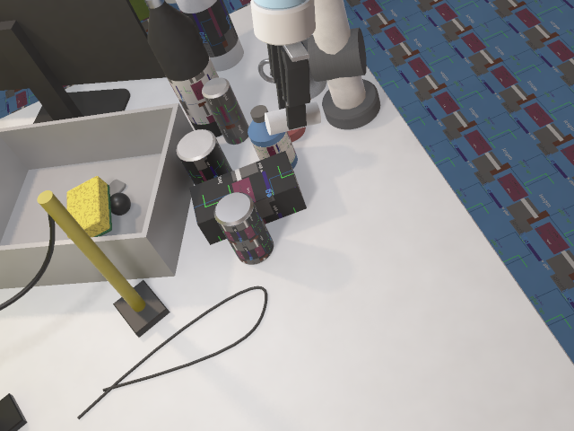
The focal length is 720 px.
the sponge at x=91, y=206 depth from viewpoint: 128.4cm.
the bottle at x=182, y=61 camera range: 126.4cm.
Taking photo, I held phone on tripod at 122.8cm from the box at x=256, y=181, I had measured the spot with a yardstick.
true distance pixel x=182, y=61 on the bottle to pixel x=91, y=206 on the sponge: 30.6cm.
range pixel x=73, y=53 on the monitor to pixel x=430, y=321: 84.9cm.
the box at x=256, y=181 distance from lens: 122.8cm.
